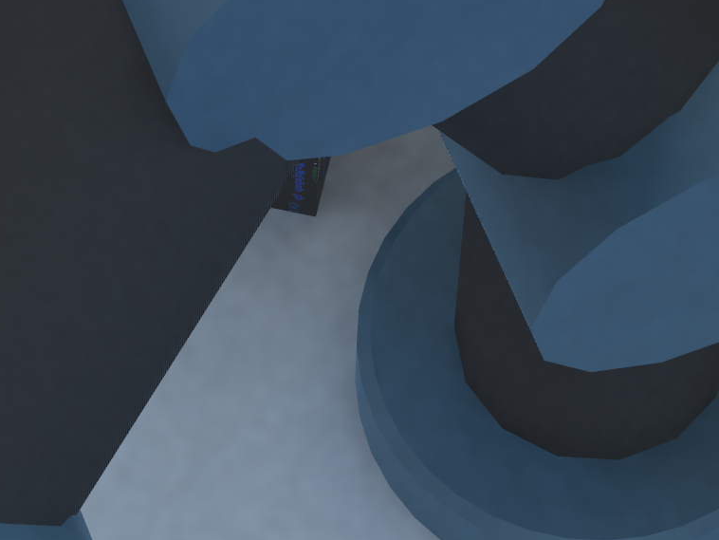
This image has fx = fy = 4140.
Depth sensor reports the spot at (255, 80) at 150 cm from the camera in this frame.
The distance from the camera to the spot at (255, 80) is 150 cm.
